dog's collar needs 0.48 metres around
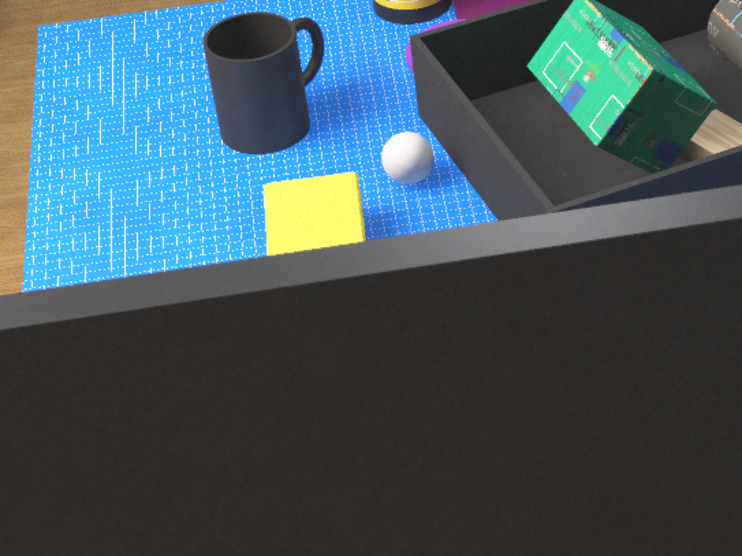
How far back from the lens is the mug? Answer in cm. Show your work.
Real size: about 11.2 cm
Edge pixels: (263, 12), (263, 153)
Size in the image = 153 - 12 = 141 px
Focal length: about 1990 px
Distance = focal length * real size / size in the image = 1990 * 11.2 / 141 = 158.1 cm
